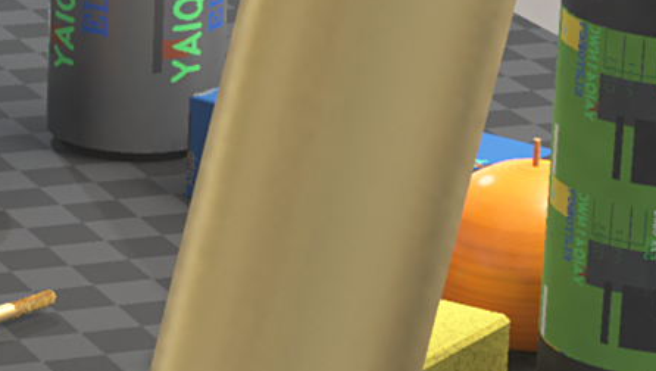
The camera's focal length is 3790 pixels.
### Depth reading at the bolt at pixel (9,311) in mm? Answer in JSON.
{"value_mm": 1385}

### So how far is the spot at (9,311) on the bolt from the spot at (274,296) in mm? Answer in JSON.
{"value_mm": 765}

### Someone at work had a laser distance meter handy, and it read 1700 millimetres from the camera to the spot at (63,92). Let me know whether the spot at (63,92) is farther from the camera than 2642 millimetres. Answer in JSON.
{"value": false}

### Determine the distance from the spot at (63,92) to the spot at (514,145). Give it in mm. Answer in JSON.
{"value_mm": 226}

